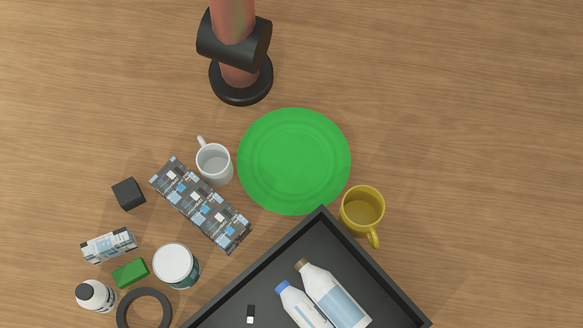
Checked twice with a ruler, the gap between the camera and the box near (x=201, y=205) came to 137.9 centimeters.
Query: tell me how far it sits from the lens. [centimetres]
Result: 137.9
